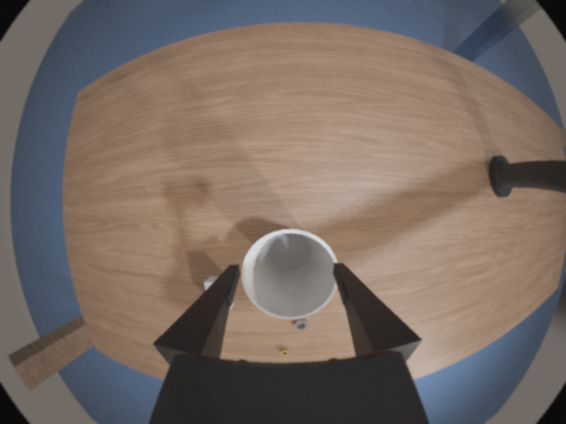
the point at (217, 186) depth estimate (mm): 285
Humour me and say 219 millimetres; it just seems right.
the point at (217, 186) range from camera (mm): 285
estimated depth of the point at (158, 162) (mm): 288
